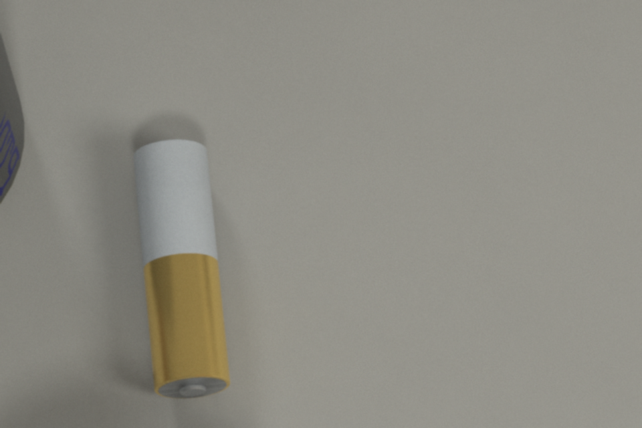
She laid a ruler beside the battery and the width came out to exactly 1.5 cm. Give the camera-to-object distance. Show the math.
Physical span = 1.5 cm (from the question)
Opposite edges: (143, 272), (218, 265)
Span in the image = √((218 - 143)² + (272 - 265)²) = 75 px
Focal length ≈ 2550 px
Distance = focal length · physical span / span in the image = 2550 · 1.5 / 75 = 51.0 cm
